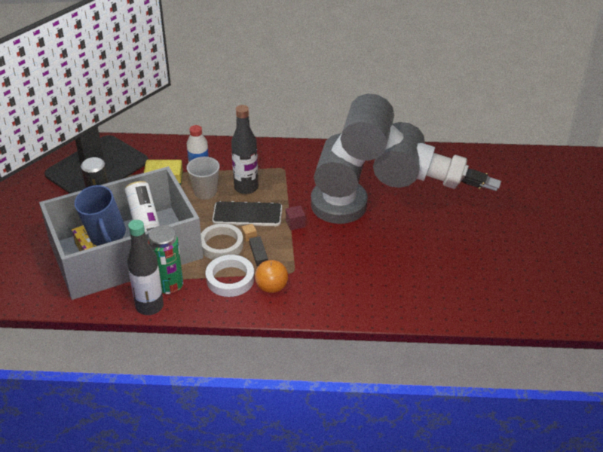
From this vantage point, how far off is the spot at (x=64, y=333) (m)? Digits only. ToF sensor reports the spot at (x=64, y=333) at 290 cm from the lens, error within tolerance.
2.9
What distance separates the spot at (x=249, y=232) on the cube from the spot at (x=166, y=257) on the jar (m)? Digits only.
0.25
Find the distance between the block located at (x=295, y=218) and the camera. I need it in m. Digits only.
2.02
